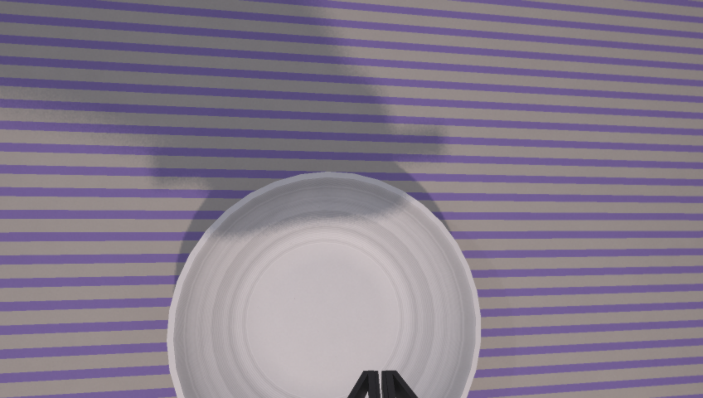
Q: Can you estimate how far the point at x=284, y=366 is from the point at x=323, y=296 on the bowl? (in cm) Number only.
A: 4.4
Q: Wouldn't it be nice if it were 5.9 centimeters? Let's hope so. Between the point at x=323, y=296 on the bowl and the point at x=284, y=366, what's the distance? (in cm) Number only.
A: 4.4
